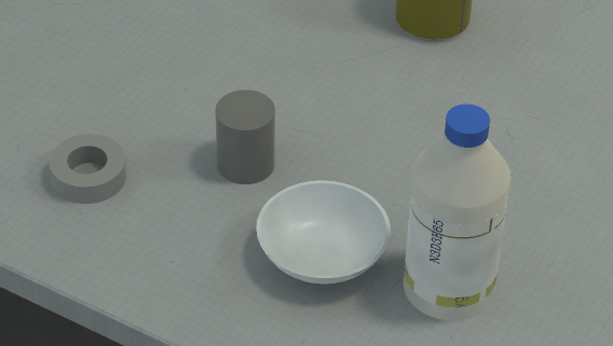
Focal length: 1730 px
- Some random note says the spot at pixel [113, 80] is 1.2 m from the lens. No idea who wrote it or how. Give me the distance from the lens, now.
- 1.47 m
